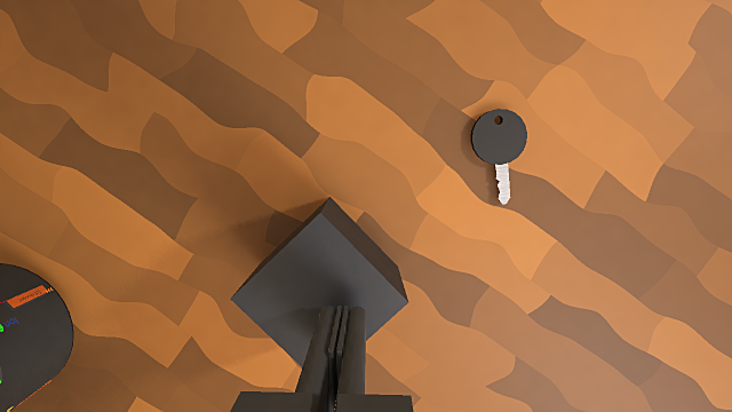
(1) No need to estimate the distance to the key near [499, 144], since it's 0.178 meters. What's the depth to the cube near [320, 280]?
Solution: about 0.144 meters
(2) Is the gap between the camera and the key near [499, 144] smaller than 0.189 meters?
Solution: yes
